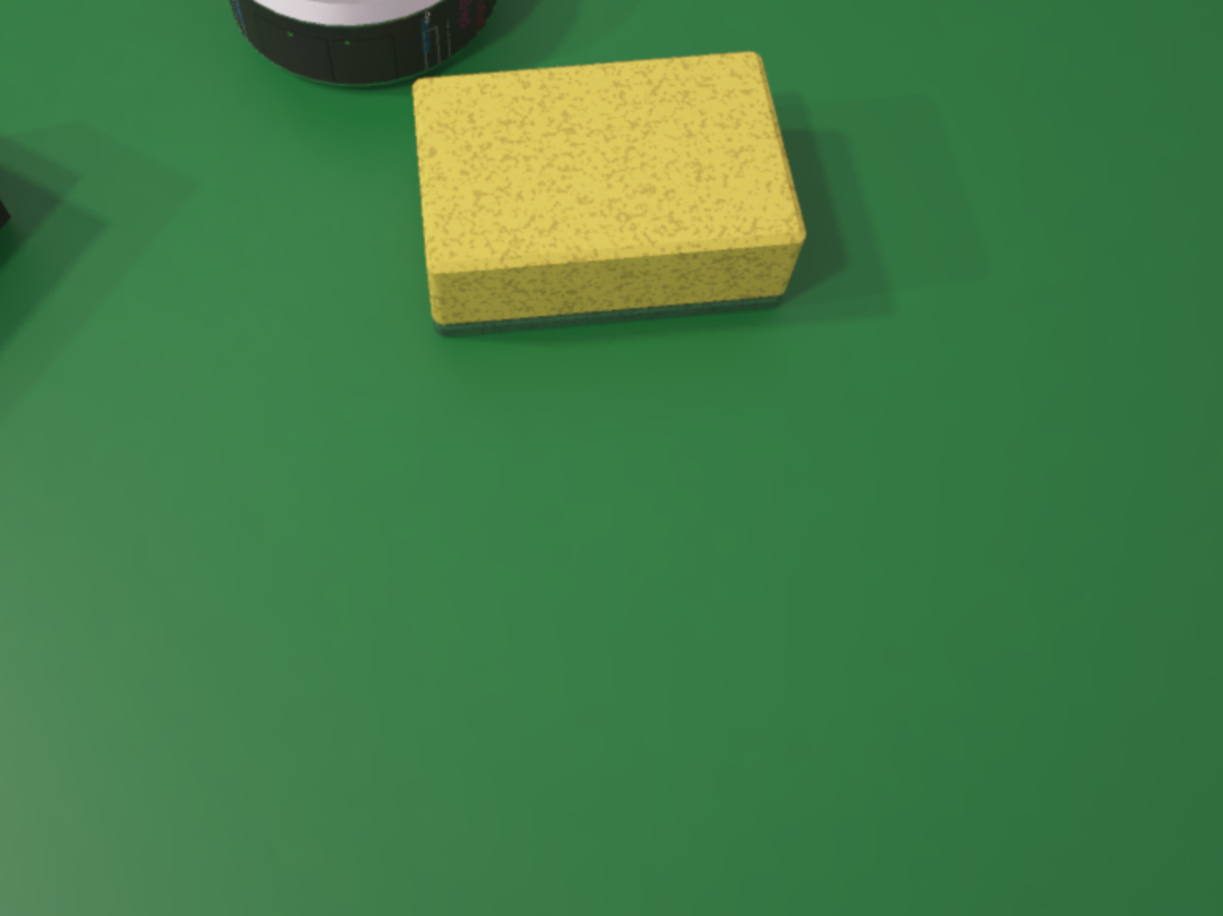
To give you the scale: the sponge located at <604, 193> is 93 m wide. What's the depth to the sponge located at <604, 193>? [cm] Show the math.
93 m can't be right, so I'll go by the picture.
Real size ~ 9.3 cm
Edges: (422, 208), (790, 177)
Apparent size = sqrt((790 - 422)**2 + (208 - 177)**2) = 369 px
Focal length ~ 1280 px
Depth = focal length * real size / apparent size = 1280 * 9.3 / 369 = 32.3 cm
